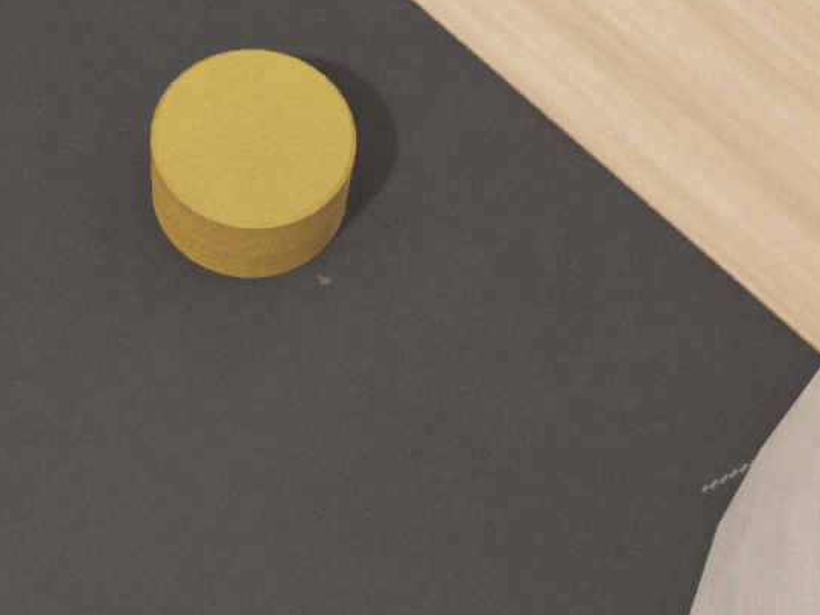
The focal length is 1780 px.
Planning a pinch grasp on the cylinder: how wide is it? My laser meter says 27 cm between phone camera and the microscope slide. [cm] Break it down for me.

Depth ≈ 31.9 cm
Edge pixels: (151, 163), (352, 163)
Apparent size = 352 − 151 = 201 px
Physical size = depth × apparent size / focal length = 31.9 × 201 / 1780 = 3.6 cm
